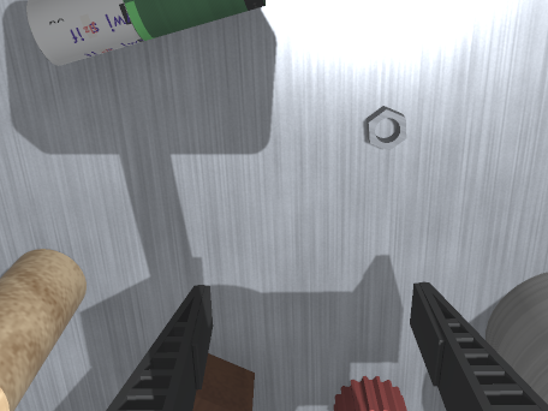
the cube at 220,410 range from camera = 215 mm
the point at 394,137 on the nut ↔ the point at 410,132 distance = 8 mm
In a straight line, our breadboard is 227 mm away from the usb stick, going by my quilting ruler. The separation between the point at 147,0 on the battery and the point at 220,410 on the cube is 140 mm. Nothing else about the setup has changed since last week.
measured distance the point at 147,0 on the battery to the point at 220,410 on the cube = 140 mm
